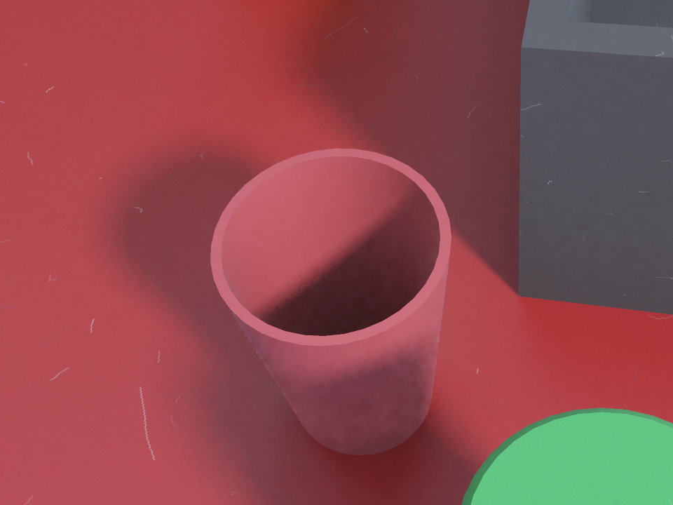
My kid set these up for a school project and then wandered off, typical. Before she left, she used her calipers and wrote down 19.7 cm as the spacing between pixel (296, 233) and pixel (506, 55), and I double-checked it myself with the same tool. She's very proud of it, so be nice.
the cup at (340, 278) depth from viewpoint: 44.7 cm
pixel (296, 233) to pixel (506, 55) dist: 19.7 cm
